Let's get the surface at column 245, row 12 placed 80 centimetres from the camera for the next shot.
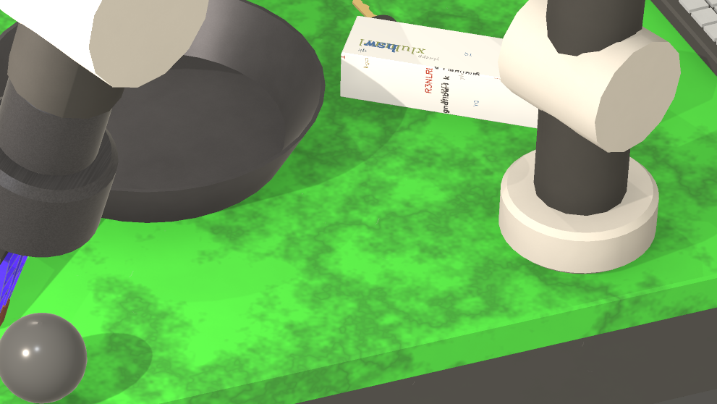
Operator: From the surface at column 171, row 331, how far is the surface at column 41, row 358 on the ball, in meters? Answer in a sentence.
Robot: The vector from the surface at column 41, row 358 on the ball to the surface at column 171, row 331 has a length of 0.12 meters.
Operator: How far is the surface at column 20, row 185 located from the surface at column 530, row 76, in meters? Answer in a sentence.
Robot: From the surface at column 20, row 185 to the surface at column 530, row 76 it is 0.51 meters.
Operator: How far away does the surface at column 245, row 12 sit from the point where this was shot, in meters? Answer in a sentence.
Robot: Measured from the camera, the surface at column 245, row 12 is 2.47 meters away.
